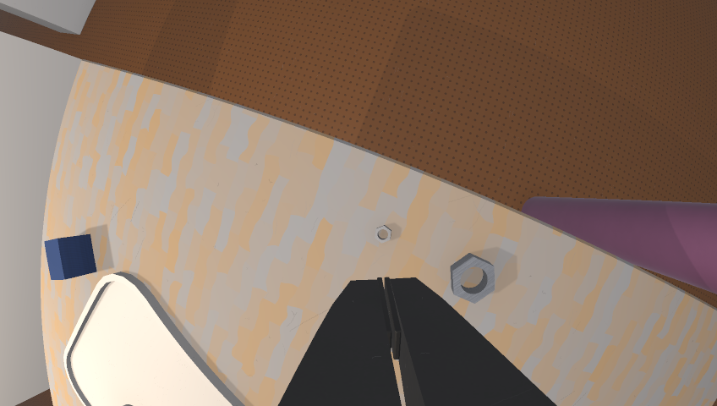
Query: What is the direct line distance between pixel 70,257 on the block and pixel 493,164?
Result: Roughly 84.3 cm.
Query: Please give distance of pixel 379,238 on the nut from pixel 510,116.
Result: Roughly 72.8 cm.
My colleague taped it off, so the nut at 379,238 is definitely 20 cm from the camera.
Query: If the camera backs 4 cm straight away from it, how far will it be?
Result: 24 cm.
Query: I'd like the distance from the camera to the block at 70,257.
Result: Roughly 22.1 cm.
